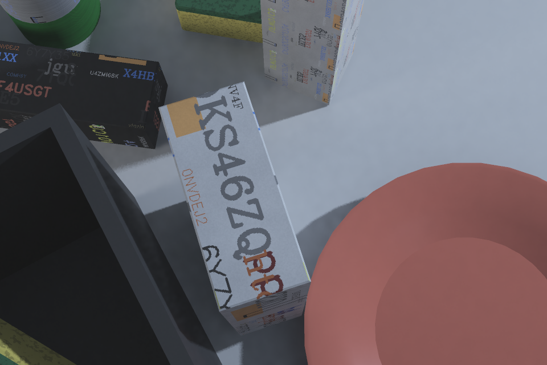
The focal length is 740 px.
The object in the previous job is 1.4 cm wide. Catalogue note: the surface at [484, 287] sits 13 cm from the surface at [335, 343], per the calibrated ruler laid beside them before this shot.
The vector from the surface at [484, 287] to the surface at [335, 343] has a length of 13 cm.
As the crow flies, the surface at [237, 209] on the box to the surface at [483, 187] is 27 cm.
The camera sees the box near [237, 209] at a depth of 40 cm.
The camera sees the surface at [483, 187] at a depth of 60 cm.
